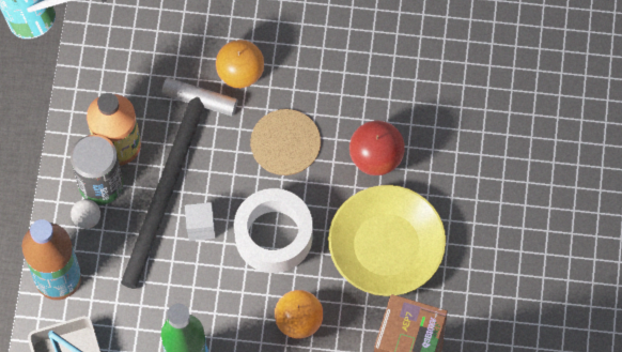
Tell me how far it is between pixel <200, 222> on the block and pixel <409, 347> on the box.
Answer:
0.4 m
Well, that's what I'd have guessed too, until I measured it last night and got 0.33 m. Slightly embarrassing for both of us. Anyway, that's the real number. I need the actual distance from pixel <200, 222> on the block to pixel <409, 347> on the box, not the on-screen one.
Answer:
0.33 m
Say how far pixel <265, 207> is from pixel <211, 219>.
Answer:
0.07 m
